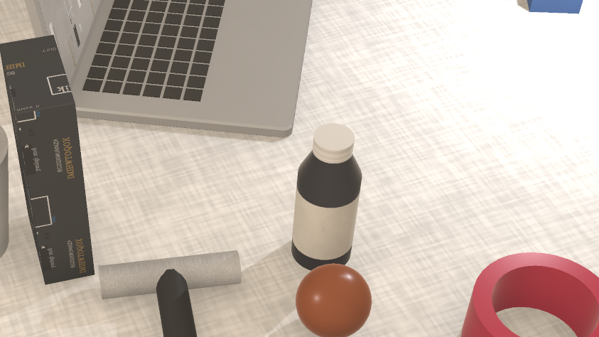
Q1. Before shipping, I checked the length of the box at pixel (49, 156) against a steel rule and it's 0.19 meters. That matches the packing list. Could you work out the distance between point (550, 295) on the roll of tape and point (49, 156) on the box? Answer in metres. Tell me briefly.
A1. 0.388 m

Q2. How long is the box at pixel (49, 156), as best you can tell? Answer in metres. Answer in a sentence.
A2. It's 0.19 m long.

